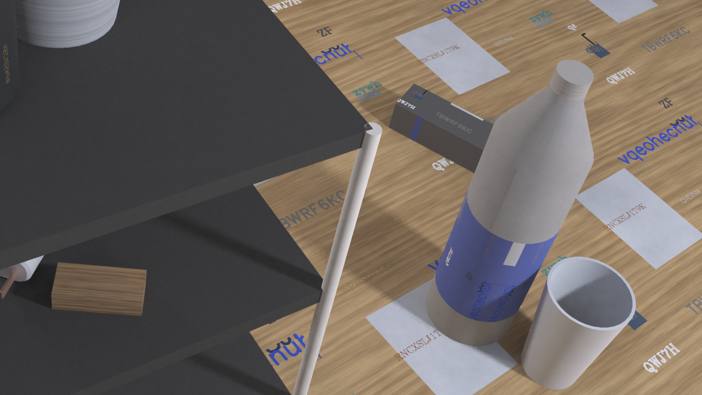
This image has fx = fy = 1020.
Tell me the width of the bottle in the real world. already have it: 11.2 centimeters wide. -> 11.2 centimeters
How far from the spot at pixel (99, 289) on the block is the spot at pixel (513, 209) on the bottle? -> 50.9 centimeters
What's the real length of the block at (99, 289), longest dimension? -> 6.7 centimeters
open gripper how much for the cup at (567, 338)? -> 9.7 centimeters
